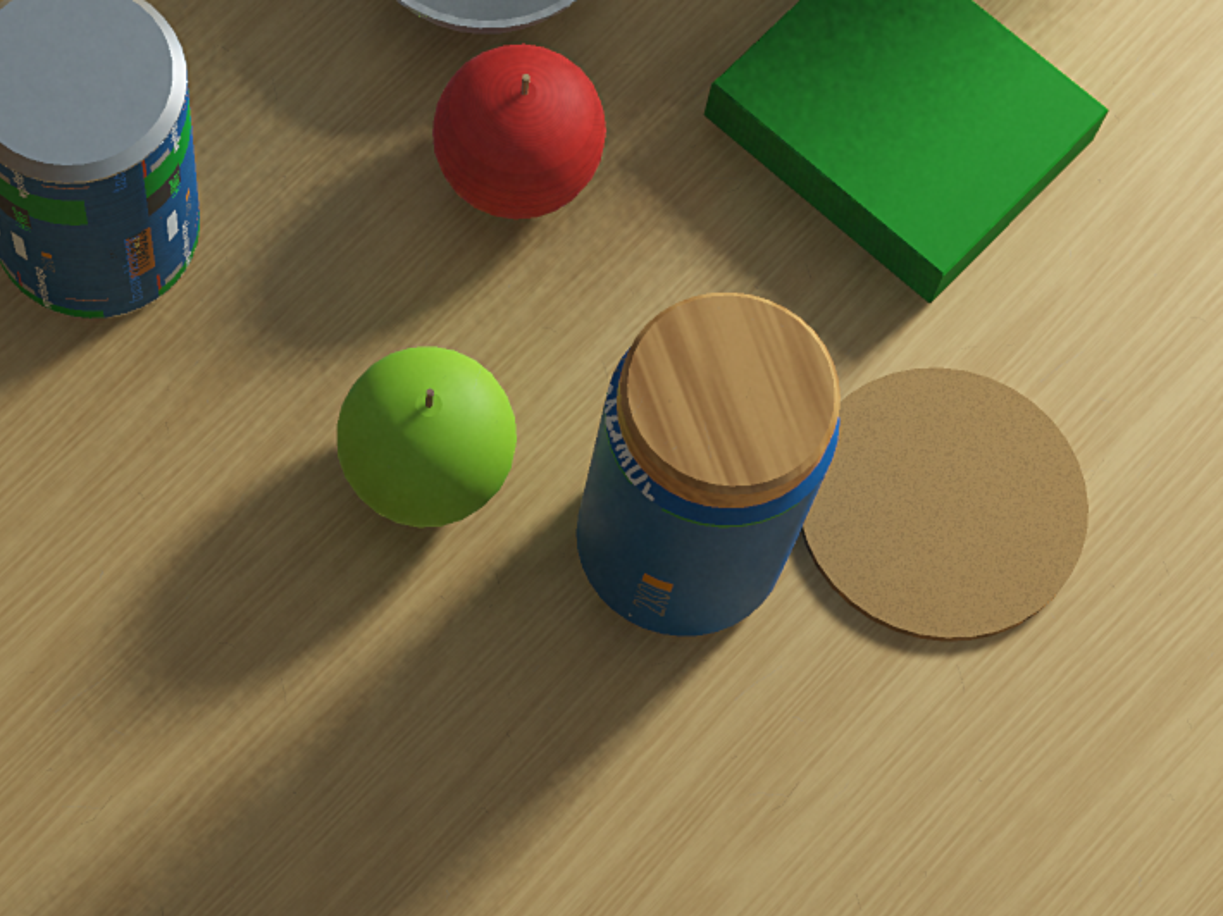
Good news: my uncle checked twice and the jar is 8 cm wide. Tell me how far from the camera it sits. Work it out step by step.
Actual span = 8.0 cm (as stated)
Opposite edges: (601, 417), (809, 510)
Apparent span = sqrt((809 - 601)^2 + (510 - 417)^2) = 228 px
Focal length: about 2830 px
Distance = focal length * actual span / apparent span = 2830 * 8.0 / 228 = 99.3 cm
